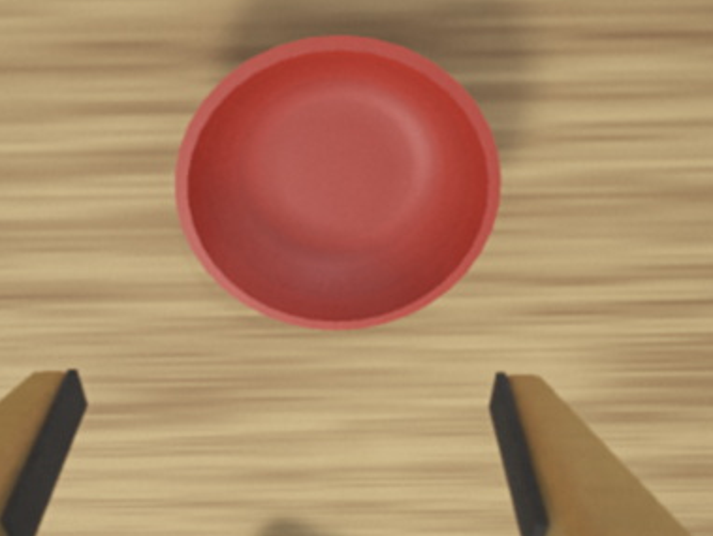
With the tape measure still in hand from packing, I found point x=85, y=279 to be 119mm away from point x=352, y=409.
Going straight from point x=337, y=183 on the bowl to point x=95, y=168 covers 79mm.
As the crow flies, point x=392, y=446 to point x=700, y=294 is 138mm.
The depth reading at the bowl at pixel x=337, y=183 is 218mm.
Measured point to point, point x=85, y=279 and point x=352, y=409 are 119mm apart.
